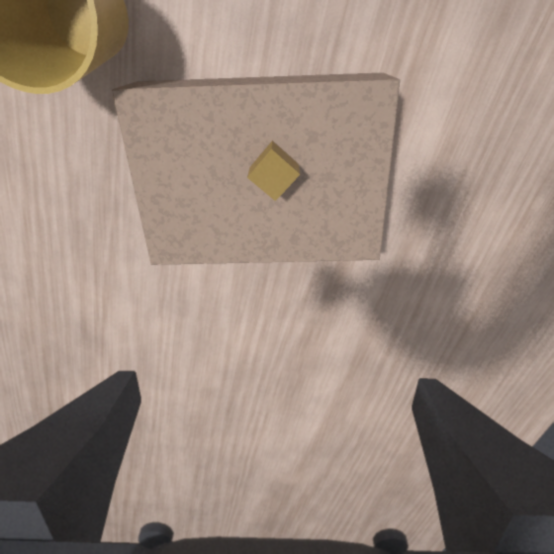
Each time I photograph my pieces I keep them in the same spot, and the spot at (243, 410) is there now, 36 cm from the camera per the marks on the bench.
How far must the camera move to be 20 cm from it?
Going by the figure you gave, it's 16 cm.

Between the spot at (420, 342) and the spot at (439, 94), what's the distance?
A string stretched from the spot at (420, 342) to the spot at (439, 94) would measure 18.1 cm.

